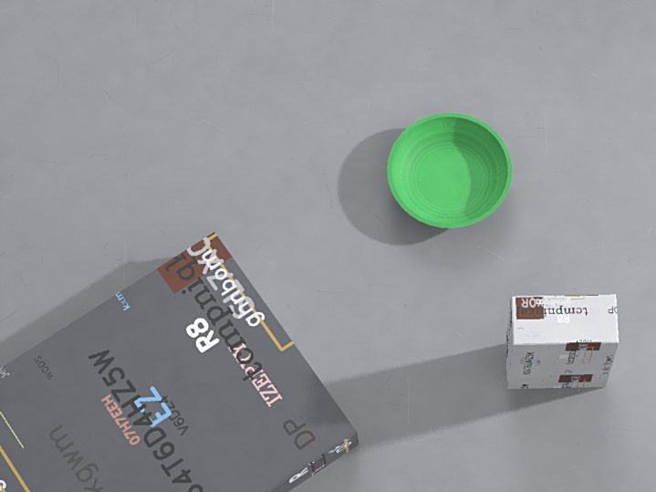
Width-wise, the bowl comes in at 0.08 metres.
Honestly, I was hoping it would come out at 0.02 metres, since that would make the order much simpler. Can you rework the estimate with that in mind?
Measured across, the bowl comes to 0.08 metres.
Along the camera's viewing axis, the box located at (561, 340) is 1.22 metres out.
